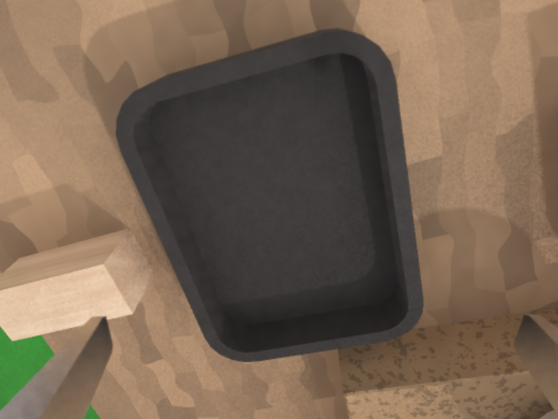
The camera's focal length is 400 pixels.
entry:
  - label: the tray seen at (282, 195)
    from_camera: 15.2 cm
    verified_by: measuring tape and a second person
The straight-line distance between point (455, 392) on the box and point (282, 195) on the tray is 10.2 cm.
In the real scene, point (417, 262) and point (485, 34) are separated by 7.7 cm, point to point.
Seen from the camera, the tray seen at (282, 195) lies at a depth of 15.2 cm.
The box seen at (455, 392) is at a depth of 15.6 cm.
